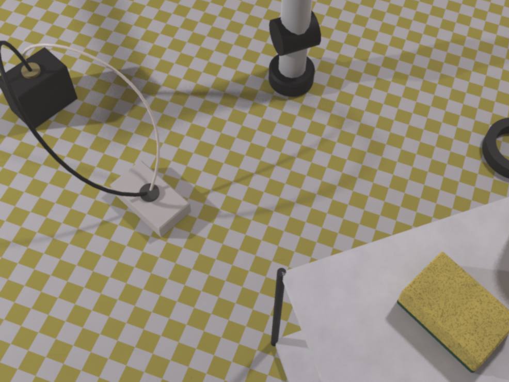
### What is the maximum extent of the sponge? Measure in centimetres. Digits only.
10.4

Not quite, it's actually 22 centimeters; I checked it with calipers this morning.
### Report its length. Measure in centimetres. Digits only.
22

